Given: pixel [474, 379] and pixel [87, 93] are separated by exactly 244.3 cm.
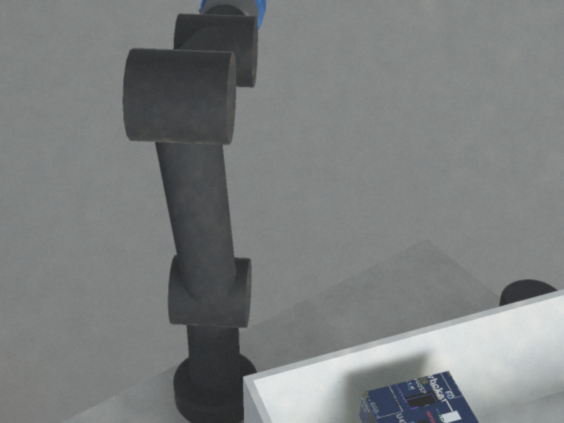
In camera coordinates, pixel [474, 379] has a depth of 114.3 cm.
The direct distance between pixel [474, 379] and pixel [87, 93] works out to 244.3 cm.
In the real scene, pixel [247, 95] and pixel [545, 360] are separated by 229.5 cm, point to point.
